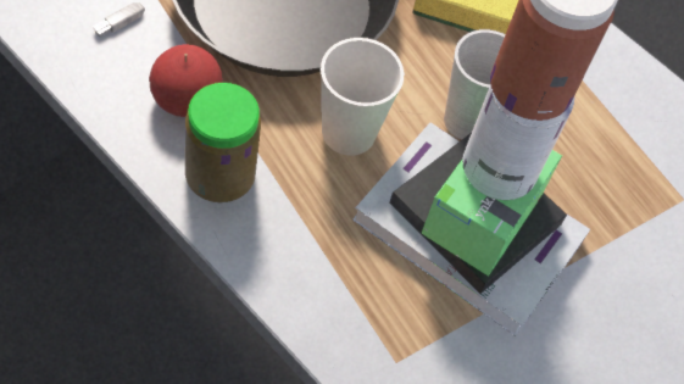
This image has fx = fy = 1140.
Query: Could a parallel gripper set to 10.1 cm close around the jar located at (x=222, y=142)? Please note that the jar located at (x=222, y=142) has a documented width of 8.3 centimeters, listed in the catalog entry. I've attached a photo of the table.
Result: Yes.
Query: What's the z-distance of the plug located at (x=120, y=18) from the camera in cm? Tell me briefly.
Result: The depth is 151.1 cm.
